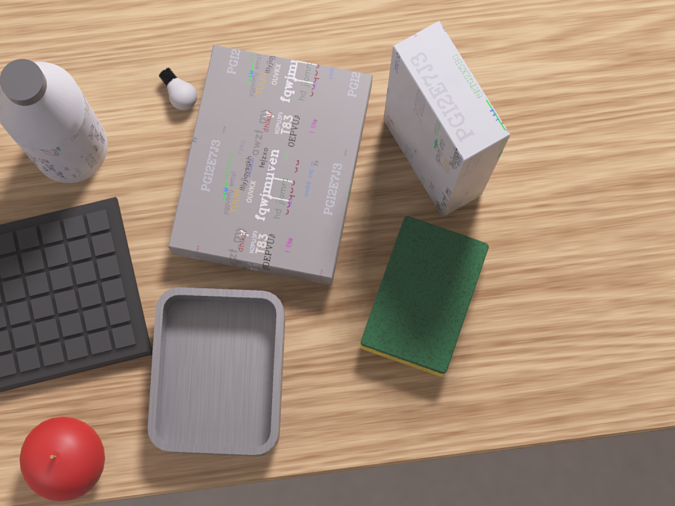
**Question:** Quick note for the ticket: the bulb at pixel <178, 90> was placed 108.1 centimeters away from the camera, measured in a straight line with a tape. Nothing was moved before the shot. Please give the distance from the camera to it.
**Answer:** 108.1 centimeters

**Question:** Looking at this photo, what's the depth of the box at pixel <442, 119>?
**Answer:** 91.4 centimeters

